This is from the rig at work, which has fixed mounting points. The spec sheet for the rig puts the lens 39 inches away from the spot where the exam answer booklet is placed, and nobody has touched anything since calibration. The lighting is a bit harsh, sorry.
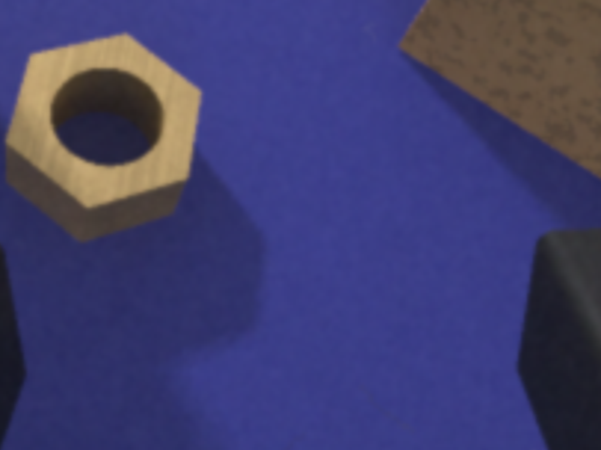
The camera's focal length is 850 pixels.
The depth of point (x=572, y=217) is 6 inches.
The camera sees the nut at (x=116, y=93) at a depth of 5 inches.
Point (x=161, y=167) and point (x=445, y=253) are 2 inches apart.
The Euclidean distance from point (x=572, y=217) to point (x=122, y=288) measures 3 inches.
